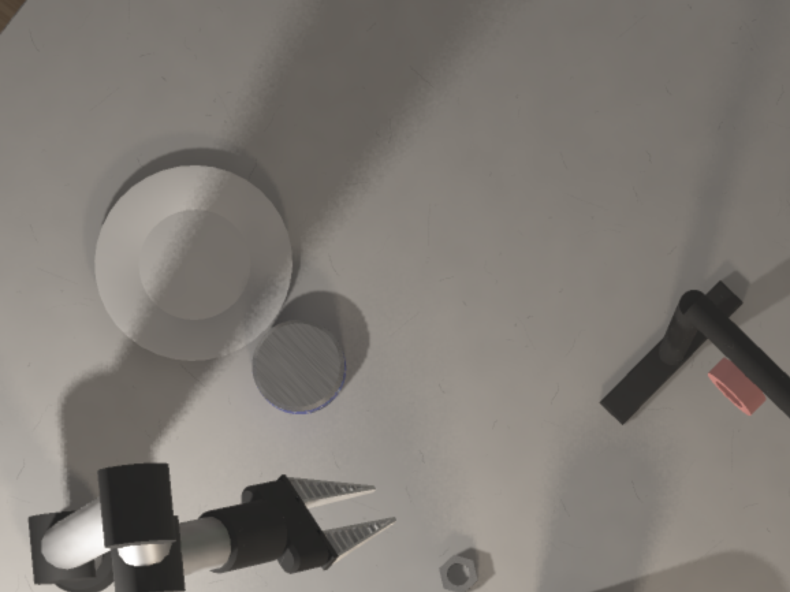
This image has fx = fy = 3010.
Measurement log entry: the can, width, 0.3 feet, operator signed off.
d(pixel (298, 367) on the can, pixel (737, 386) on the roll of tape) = 1.6 feet
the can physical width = 0.3 feet
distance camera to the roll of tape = 9.1 feet
